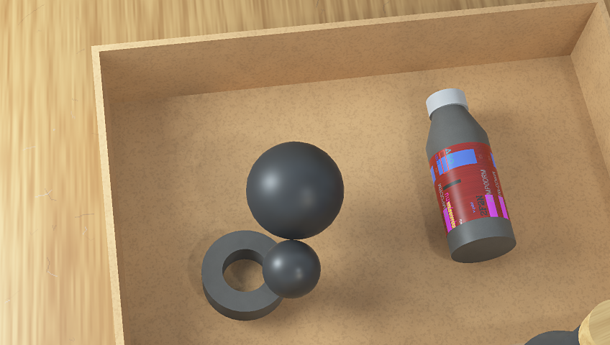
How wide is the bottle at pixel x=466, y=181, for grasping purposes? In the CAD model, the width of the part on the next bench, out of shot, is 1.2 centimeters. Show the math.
Distance ≈ 75.9 cm
Edge pixels: (433, 183), (496, 167)
Apparent size = √((496 − 433)² + (183 − 167)²) = 65 px
Focal length ≈ 1050 px
Physical size = distance × apparent size / focal length = 75.9 × 65 / 1050 = 4.7 cm
